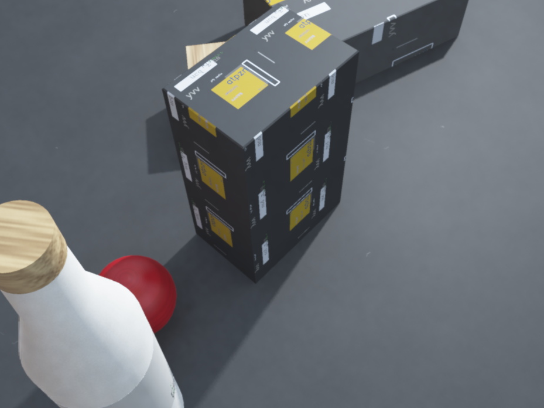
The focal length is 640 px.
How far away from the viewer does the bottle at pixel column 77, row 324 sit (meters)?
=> 0.265
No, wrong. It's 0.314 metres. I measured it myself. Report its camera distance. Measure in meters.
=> 0.314
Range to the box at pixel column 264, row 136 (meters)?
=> 0.408
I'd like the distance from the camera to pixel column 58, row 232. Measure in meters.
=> 0.278
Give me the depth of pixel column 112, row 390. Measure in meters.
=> 0.352
